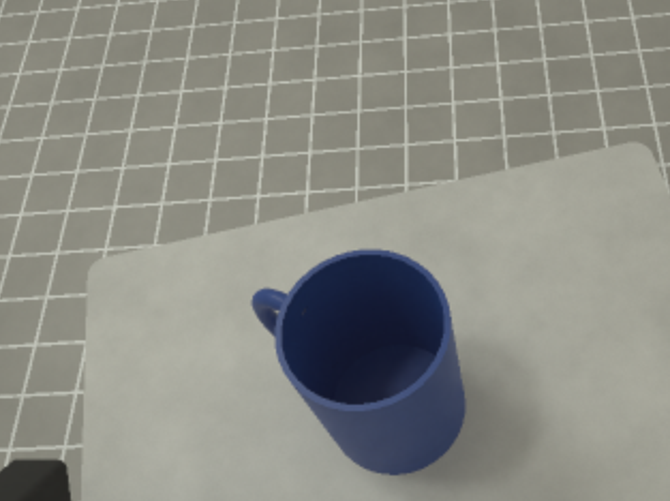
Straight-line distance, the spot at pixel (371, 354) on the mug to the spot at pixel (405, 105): 19.9cm.
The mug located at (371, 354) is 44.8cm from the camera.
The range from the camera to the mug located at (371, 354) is 44.8cm.
